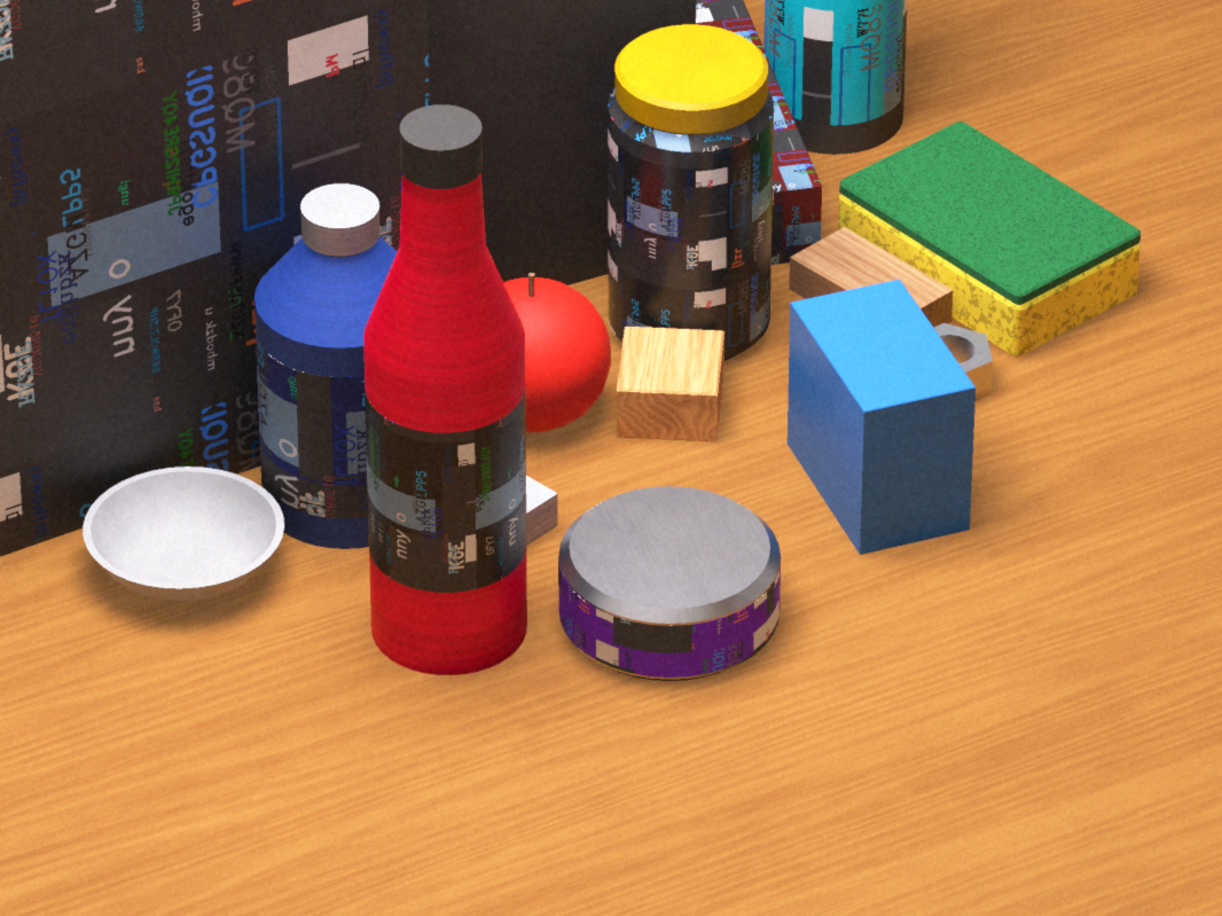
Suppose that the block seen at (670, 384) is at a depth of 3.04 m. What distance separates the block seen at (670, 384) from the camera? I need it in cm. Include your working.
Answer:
Depth = 304.0 cm (given)
There's nothing to calculate: the depth is 304.0 cm.
